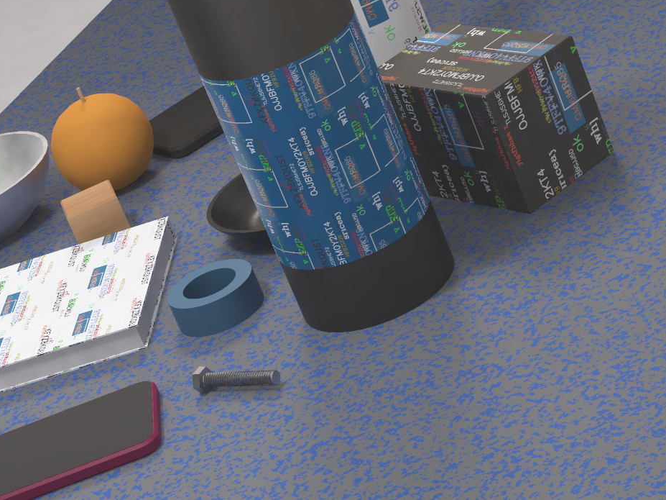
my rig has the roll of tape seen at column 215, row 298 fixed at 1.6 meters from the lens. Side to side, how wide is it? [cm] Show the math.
Depth = 160.0 cm (given)
Edge pixels: (174, 316), (256, 279)
Apparent span = √((256 − 174)² + (316 − 279)²) = 90 px
Focal length ≈ 2710 px
Physical span = depth × apparent span ÷ focal length = 160.0 × 90 ÷ 2710 = 5.3 cm
